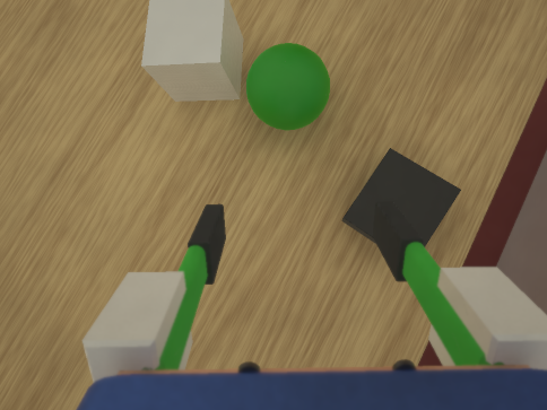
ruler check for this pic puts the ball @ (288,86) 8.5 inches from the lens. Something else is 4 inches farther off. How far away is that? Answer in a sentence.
That would be 12.5 inches.
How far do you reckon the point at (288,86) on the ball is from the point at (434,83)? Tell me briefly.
Straight line: 4.9 inches.
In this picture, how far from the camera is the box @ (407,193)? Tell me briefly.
9.1 inches from the camera.
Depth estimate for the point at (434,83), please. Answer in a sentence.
The depth is 10.2 inches.
